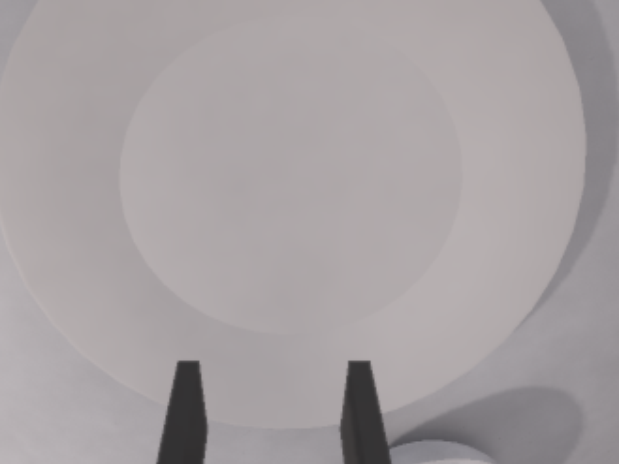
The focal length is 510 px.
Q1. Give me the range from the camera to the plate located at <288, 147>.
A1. 21.2 cm.

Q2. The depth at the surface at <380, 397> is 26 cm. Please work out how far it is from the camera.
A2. 26 cm.

